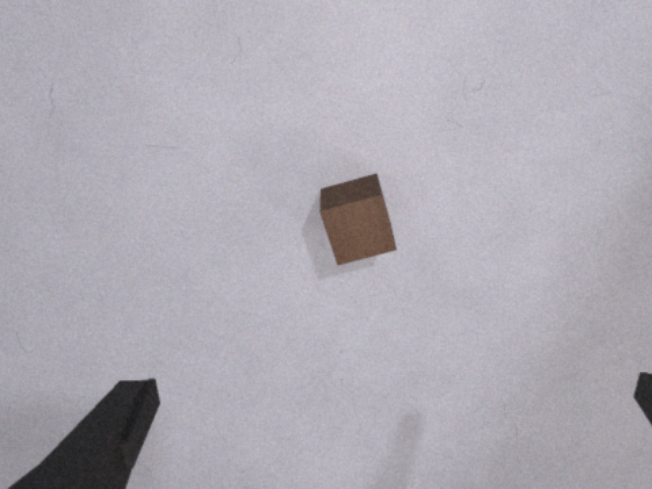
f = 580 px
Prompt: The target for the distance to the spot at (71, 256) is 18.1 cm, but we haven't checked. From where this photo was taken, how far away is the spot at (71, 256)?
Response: In camera coordinates, the spot at (71, 256) has a depth of 24.7 cm.

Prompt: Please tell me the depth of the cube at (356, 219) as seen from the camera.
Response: The distance between the lens and the cube at (356, 219) is 21.3 cm.

